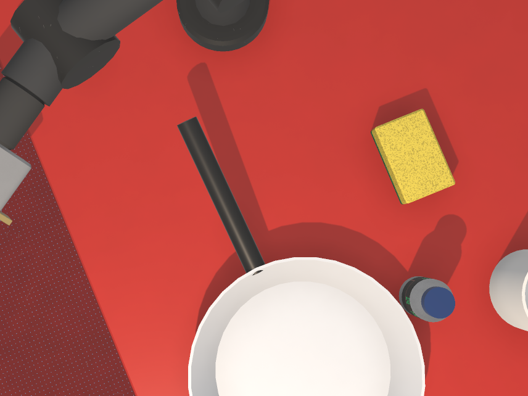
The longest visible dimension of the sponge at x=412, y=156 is 86mm.
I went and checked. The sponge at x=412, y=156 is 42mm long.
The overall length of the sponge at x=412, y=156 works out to 42mm.
